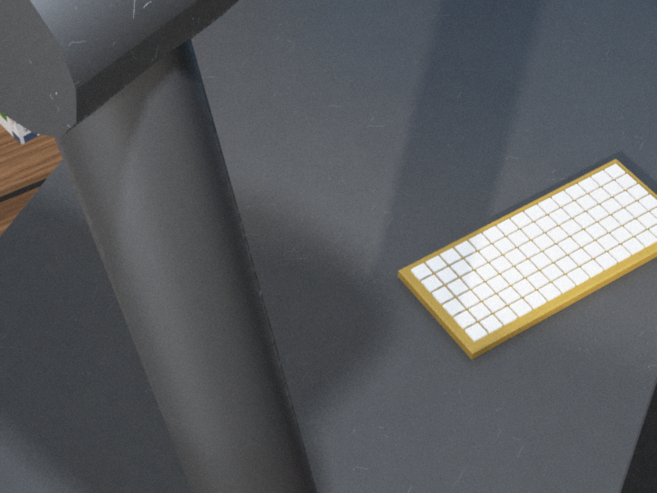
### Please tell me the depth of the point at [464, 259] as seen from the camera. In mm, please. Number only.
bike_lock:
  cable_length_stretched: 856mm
1336

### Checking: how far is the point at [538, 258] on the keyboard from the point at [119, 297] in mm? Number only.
707

